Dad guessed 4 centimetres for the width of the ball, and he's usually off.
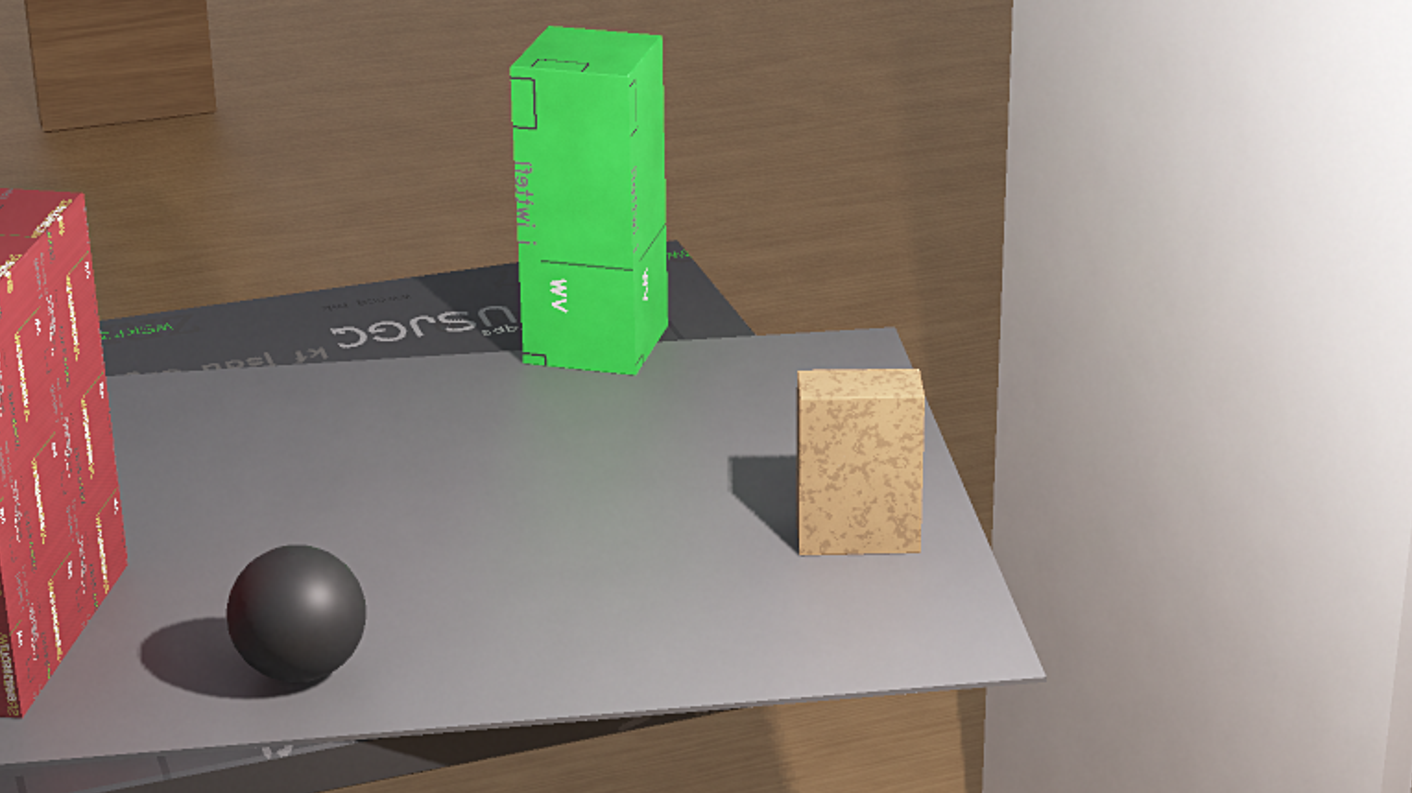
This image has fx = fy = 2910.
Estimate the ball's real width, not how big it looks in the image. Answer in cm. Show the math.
Depth: about 139.3 cm
Opposite edges: (227, 613), (366, 613)
Size in pixels = 366 - 227 = 139 px
Actual size = depth * size in pixels / focal length = 139.3 * 139 / 2910 = 6.7 cm
